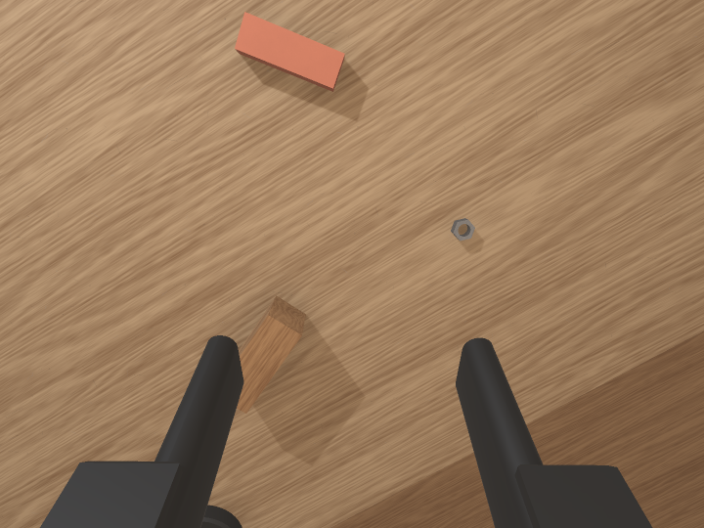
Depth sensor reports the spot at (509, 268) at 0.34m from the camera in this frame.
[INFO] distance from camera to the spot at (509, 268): 0.34m.
